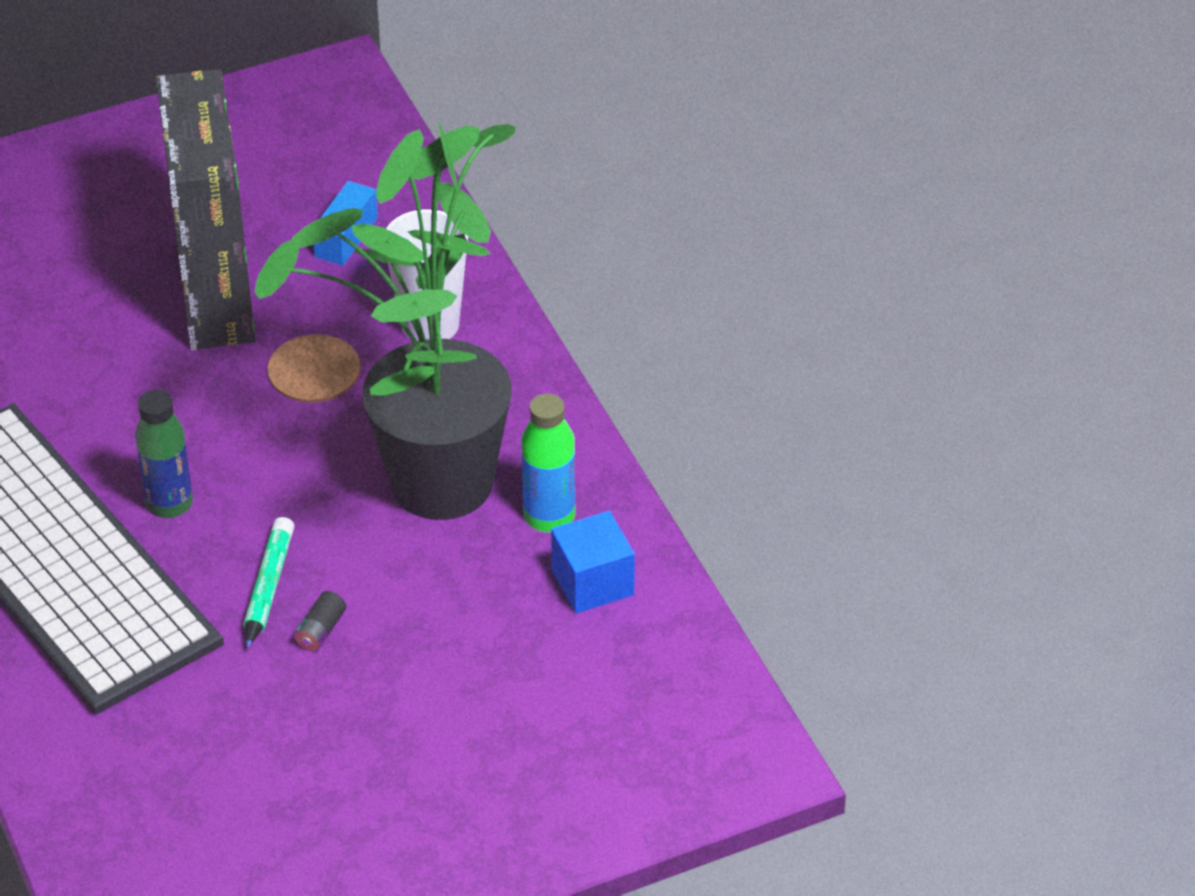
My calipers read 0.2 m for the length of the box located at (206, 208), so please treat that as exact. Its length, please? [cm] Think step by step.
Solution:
Real size ~ 20.0 cm, as given
There's nothing to calculate: the length is 20.0 cm.
